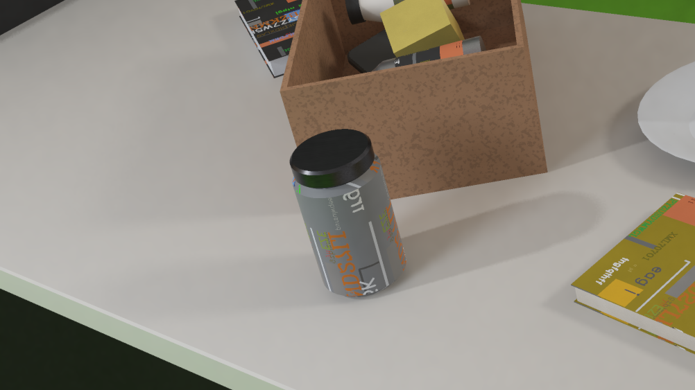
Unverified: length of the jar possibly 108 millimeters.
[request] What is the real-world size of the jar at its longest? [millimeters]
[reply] 127 millimeters
